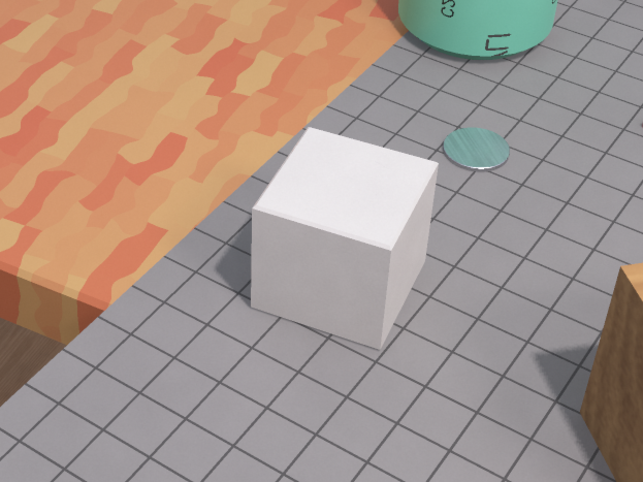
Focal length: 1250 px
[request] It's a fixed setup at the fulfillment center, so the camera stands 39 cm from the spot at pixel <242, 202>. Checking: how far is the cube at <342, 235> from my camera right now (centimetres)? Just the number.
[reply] 32.4
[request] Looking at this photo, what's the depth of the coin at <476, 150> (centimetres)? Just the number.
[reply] 41.2
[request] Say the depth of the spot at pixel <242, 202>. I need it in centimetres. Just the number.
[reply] 39
